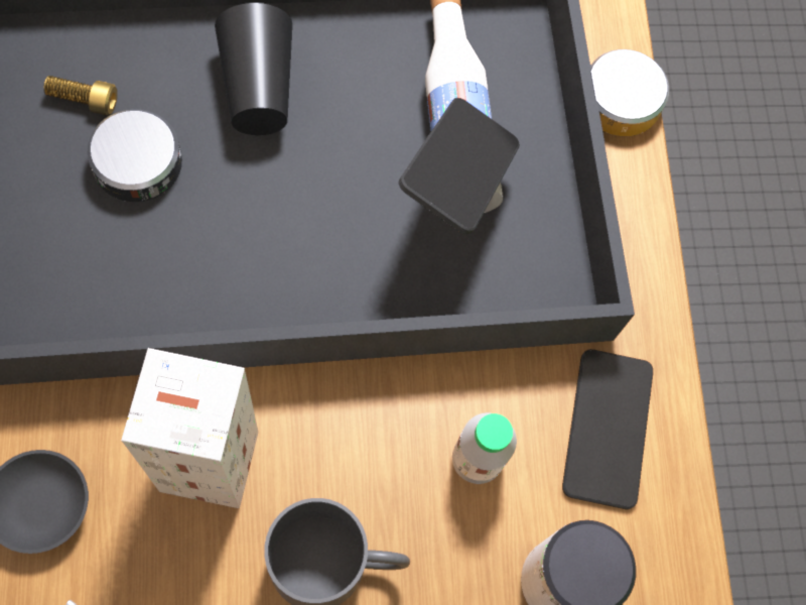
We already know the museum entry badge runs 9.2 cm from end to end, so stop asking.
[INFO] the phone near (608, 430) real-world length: 14 cm.
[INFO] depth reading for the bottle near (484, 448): 90.2 cm.
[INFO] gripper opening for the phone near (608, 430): 6.7 cm.
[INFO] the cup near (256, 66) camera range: 103.7 cm.
